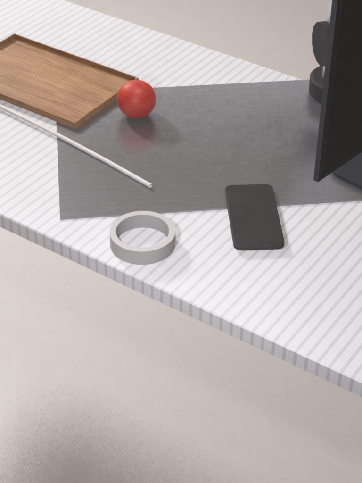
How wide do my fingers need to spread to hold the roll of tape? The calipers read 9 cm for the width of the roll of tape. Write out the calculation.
True size ~ 9.0 cm, as given
There's nothing to calculate: the width is 9.0 cm.
